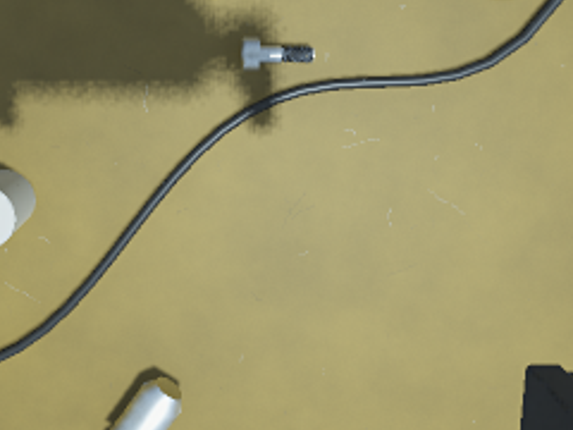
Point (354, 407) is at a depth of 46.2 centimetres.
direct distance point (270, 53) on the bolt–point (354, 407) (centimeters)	25.3
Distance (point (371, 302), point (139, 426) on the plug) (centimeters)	17.3
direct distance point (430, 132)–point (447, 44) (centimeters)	5.6
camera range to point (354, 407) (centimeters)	46.2
